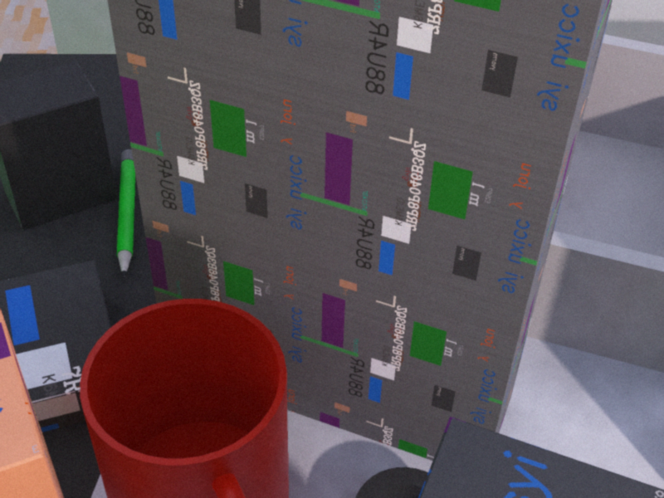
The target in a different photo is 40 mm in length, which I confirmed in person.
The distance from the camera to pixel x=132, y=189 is 633 mm.
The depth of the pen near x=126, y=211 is 617 mm.
